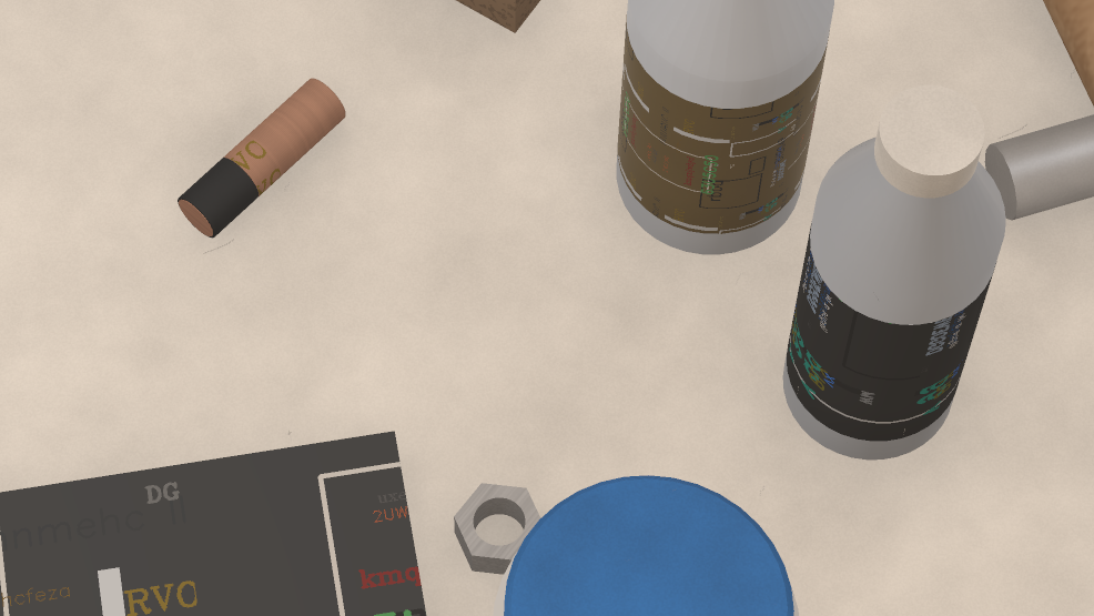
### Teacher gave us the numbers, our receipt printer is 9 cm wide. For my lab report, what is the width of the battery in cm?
1.8 cm

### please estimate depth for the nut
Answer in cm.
98.4 cm

